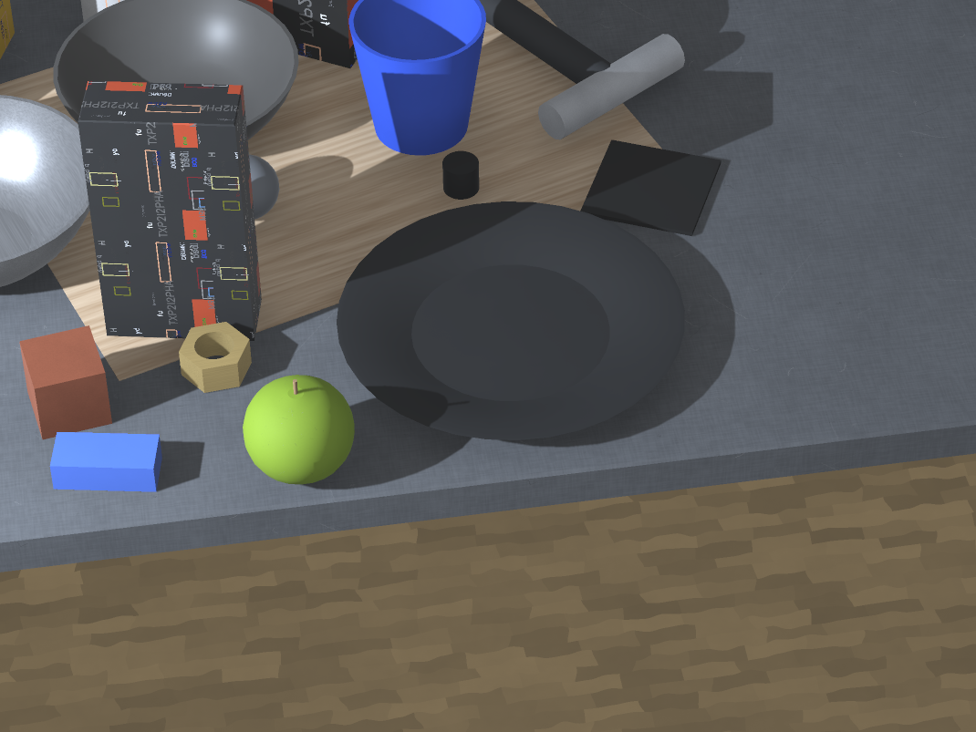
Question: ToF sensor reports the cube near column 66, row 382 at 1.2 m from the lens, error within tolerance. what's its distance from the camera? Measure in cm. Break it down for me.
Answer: Distance from the camera: about 120.0 cm (given)
No estimate is needed, so the answer is 120.0 cm.
